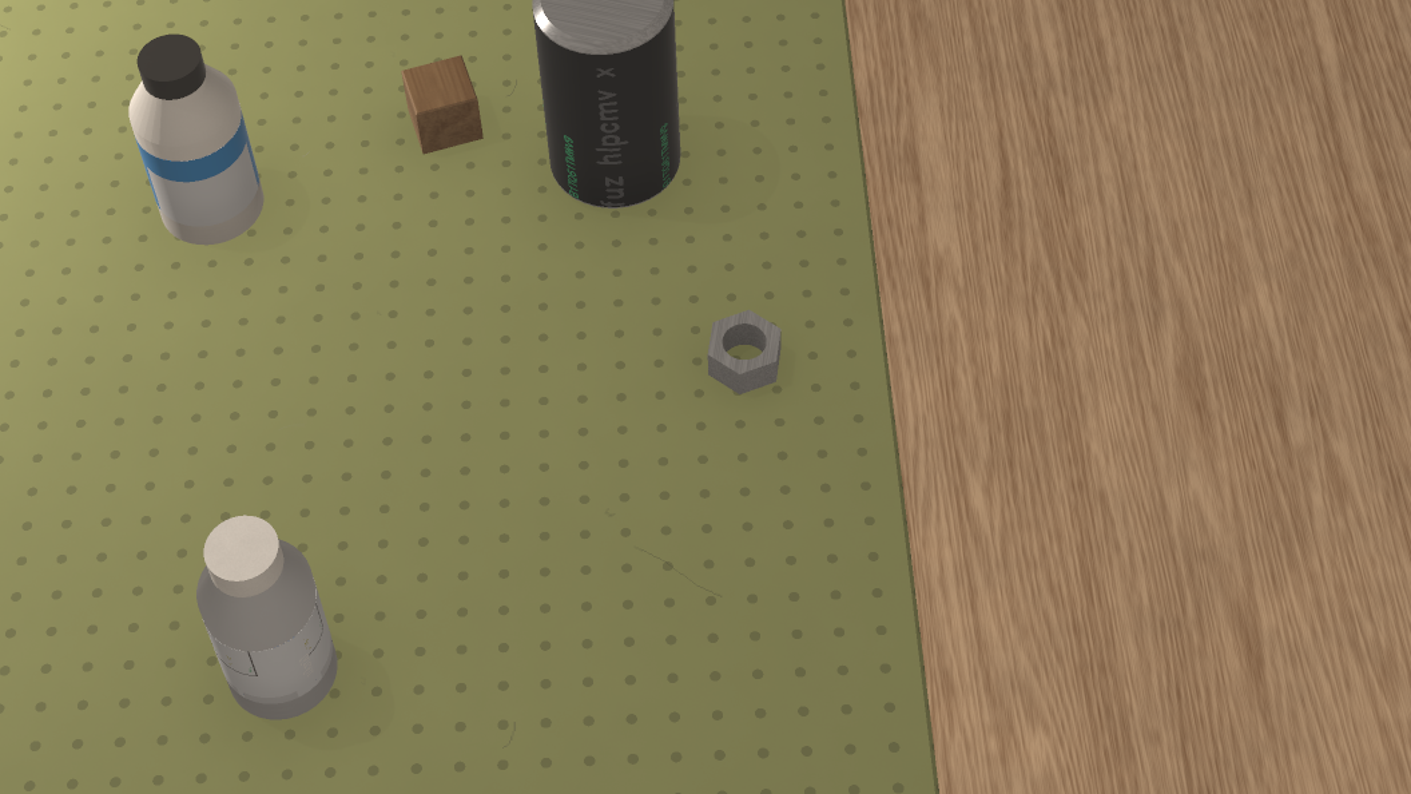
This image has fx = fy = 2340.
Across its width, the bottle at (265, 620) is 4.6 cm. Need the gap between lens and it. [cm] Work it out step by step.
Actual size = 4.6 cm (from the question)
Endpoints: (210, 637), (318, 596)
Size in pixels = √((318 - 210)² + (637 - 596)²) = 116 px
Distance = focal length · actual size / size in pixels = 2340 · 4.6 / 116 = 92.8 cm
